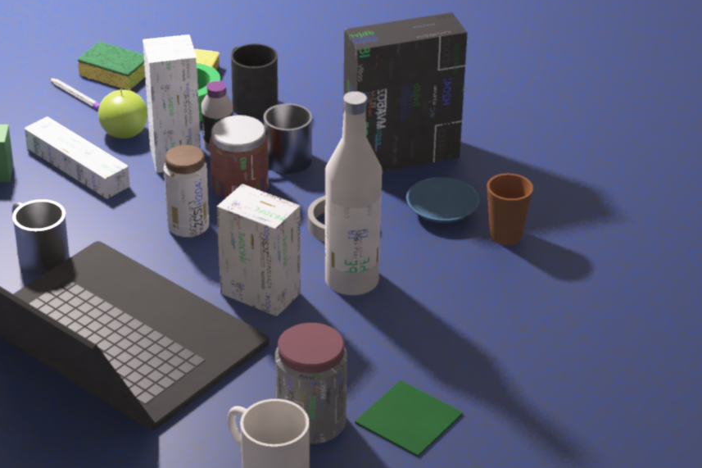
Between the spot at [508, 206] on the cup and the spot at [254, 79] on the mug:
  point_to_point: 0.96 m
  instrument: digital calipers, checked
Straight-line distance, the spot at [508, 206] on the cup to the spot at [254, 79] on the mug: 0.96 m.
